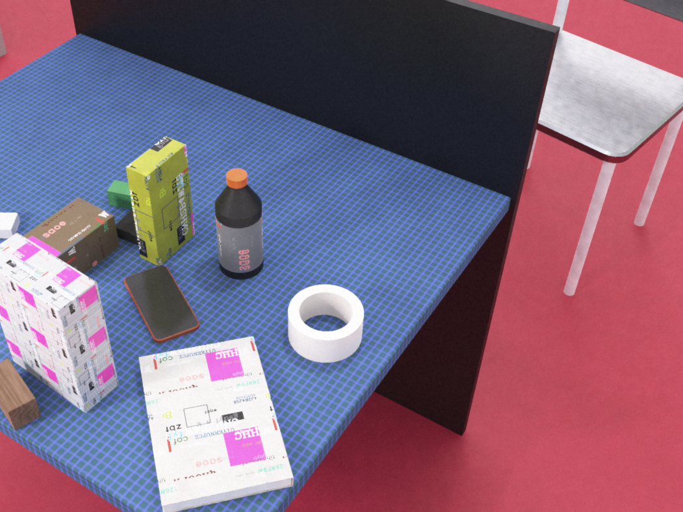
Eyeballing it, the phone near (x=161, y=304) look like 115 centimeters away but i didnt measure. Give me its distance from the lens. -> Approximately 128.2 centimeters
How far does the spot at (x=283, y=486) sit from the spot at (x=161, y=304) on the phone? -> Approximately 35.2 centimeters
